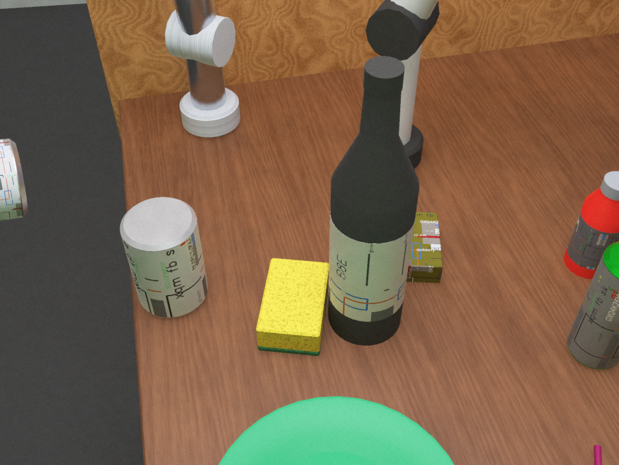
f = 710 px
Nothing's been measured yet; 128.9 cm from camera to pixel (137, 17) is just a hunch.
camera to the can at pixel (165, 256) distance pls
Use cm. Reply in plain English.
Roughly 67.2 cm.
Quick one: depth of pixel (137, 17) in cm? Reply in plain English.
93.4 cm, roughly.
